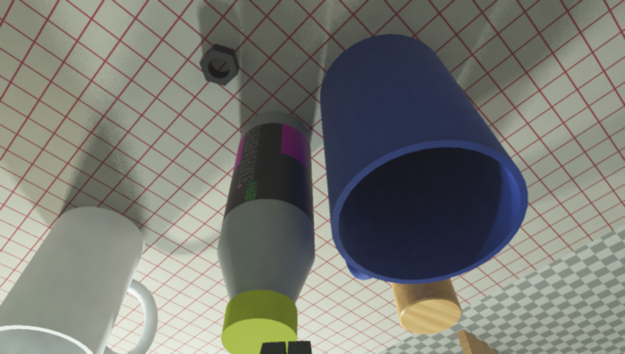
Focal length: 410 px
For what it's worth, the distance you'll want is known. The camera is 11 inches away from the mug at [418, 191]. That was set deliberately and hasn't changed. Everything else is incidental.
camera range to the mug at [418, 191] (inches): 11
